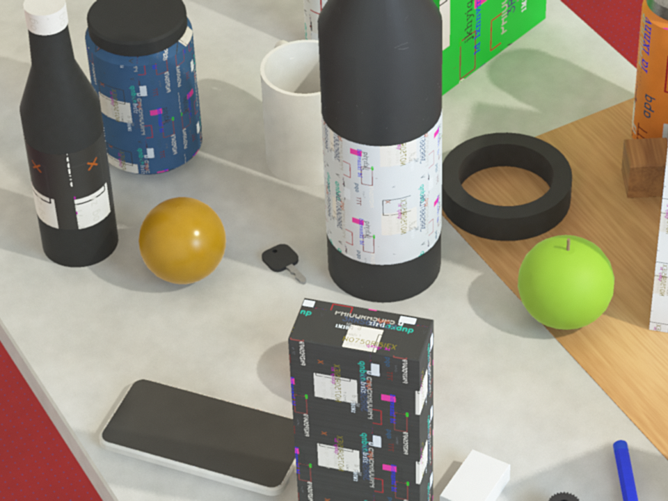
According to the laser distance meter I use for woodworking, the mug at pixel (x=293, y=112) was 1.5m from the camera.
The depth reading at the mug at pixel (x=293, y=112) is 1.5m.
